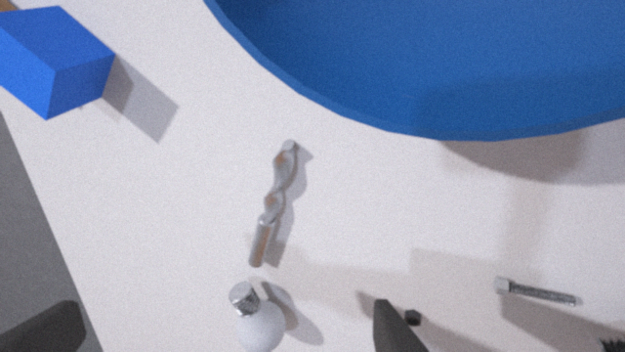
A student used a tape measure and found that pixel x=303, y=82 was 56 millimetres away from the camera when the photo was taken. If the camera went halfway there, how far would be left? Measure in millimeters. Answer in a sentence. That comes to 28 millimetres.
